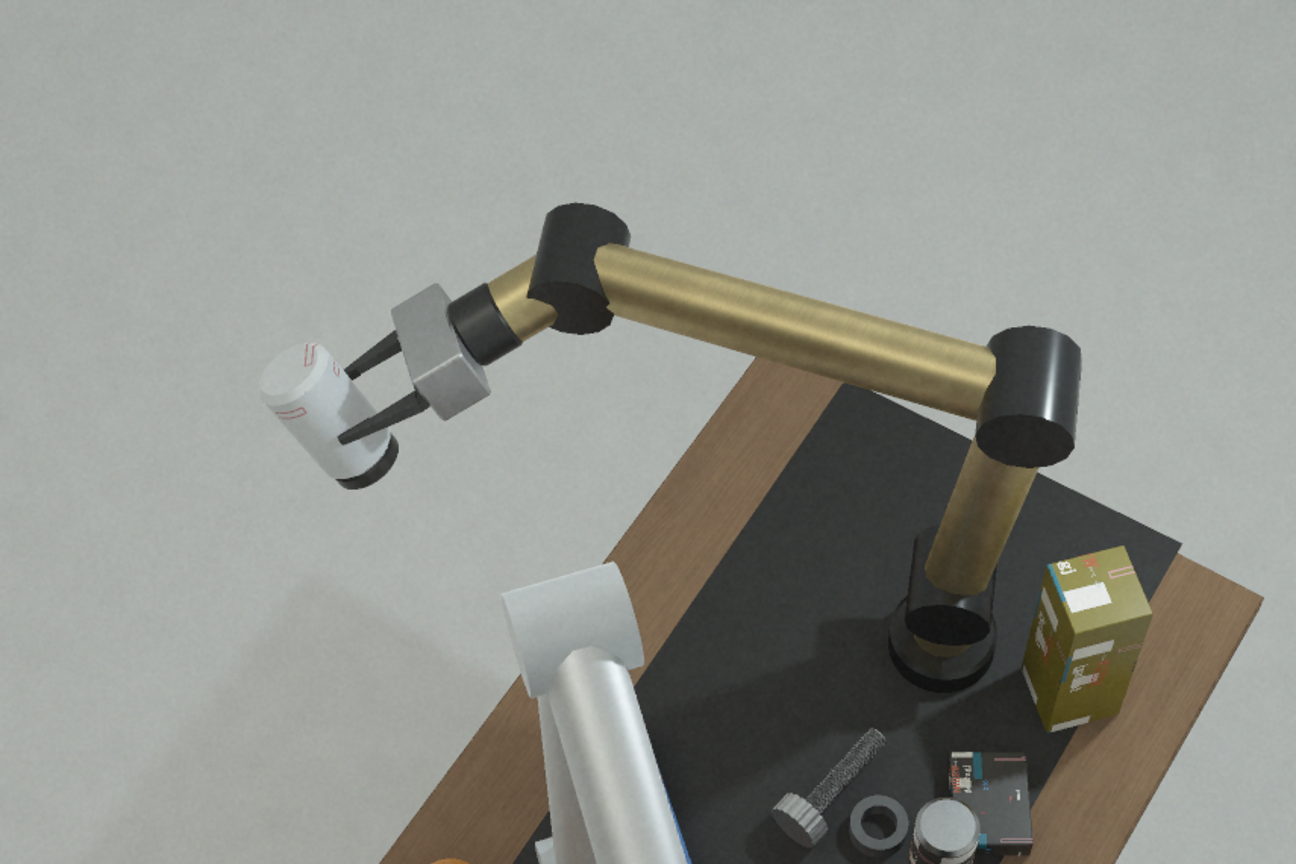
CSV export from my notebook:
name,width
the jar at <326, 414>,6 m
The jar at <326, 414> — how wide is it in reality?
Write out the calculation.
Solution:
6 m can't be right, so I'll go by the picture.
Depth ≈ 188.9 cm
Opposite edges: (298, 443), (358, 391)
Size in pixels = √((358 − 298)² + (443 − 391)²) = 79 px
Focal length ≈ 2290 px
True size = depth × size in pixels / focal length = 188.9 × 79 / 2290 = 6.5 cm
